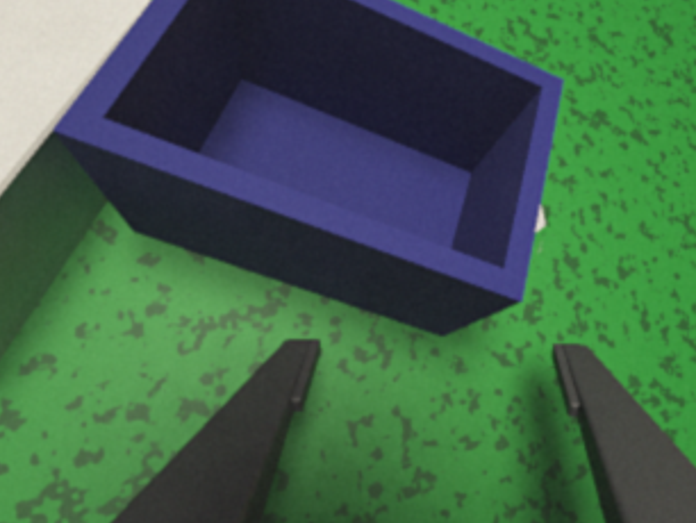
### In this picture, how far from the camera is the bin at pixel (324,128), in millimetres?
158

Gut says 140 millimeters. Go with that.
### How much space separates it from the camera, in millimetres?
158

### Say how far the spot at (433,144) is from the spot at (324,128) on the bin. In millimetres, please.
36

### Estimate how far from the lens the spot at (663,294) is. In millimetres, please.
161

